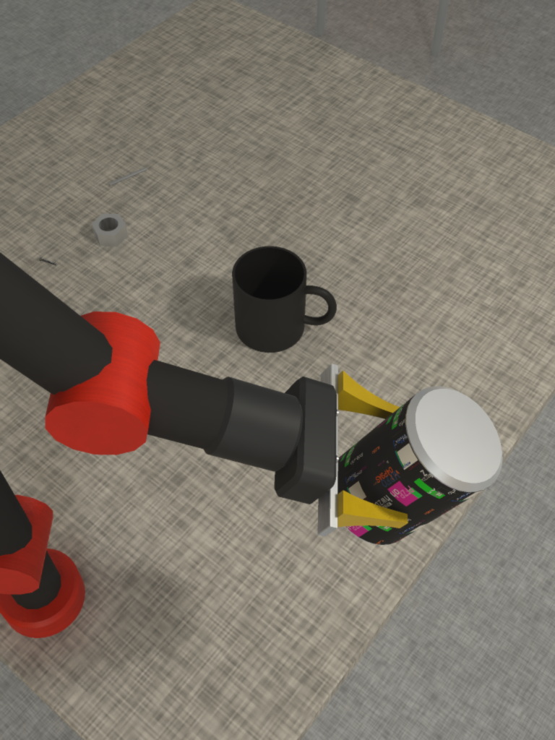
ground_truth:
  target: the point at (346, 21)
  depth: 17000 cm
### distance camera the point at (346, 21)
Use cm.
About 274.7 cm, going by the photo. Is 17000 cm a typo?

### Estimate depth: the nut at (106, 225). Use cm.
Roughly 107.9 cm

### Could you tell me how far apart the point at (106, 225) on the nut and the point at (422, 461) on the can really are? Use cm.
Roughly 69.6 cm

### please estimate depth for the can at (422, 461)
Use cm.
Roughly 50.6 cm

